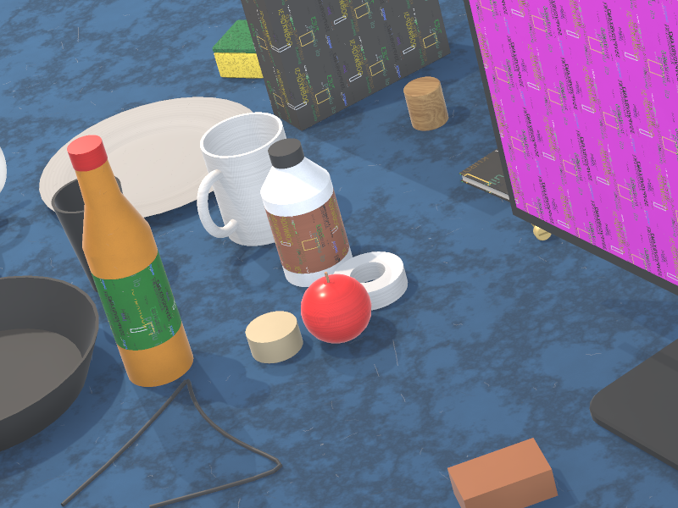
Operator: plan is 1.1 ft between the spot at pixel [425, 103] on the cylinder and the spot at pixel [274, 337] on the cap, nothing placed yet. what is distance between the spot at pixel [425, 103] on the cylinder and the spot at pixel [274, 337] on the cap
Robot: Looks like 1.2 ft.
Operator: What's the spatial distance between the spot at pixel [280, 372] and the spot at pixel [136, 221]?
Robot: That's roughly 0.6 ft.
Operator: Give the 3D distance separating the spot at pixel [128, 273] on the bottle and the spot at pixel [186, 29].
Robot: About 2.3 ft, straight-line.
